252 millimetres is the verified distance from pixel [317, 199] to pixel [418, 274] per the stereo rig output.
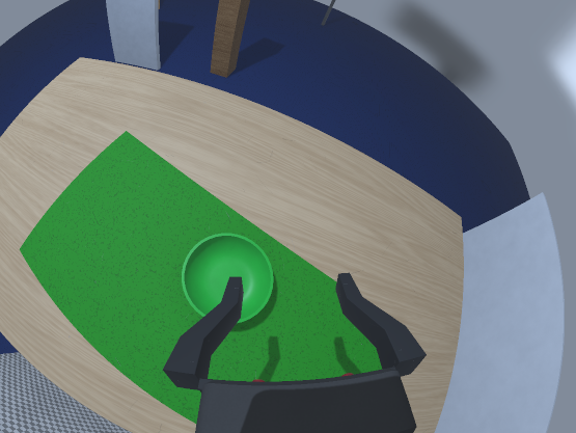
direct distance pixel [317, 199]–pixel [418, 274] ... 252 millimetres
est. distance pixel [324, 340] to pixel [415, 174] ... 1858 millimetres
